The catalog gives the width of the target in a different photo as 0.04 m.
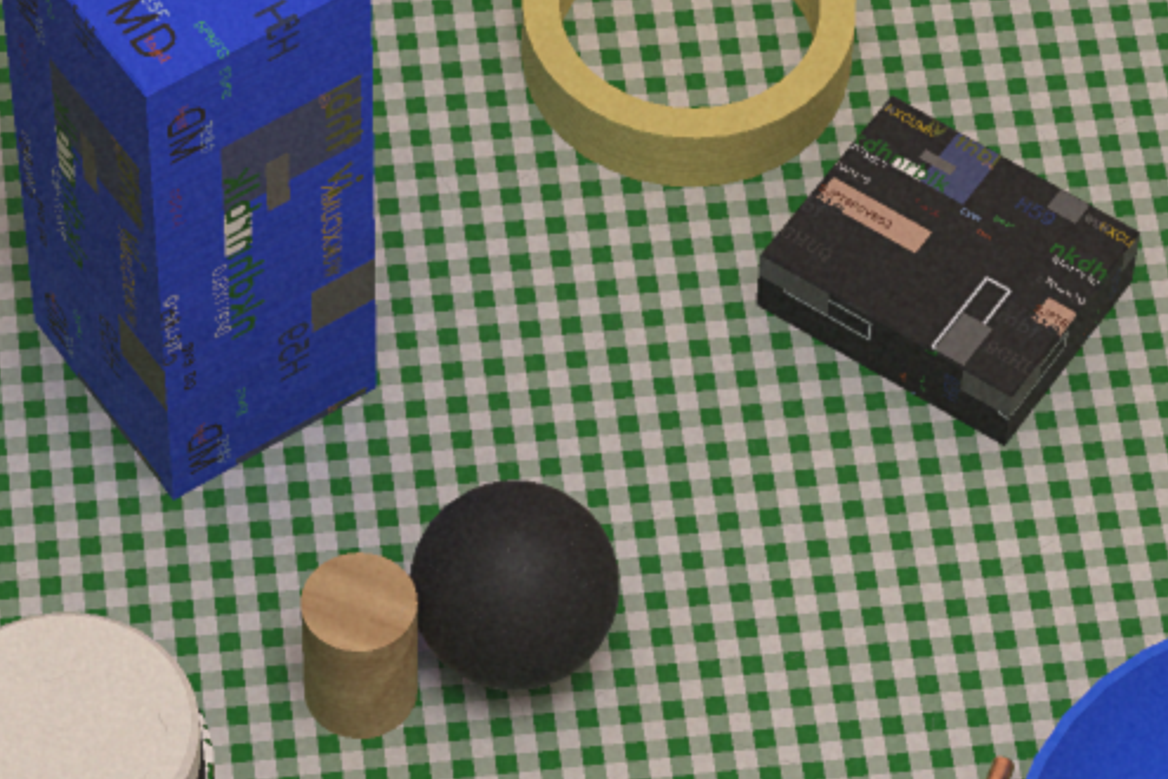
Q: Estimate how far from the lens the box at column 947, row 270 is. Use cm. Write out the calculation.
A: Actual span ≈ 8.8 cm
Opposite edges: (812, 191), (1081, 344)
Span in pixels = sqrt((1081 - 812)^2 + (344 - 191)^2) = 309 px
Focal length ≈ 5690 px
Distance from the camera = focal length * actual span / span in pixels = 5690 * 8.8 / 309 = 162.0 cm
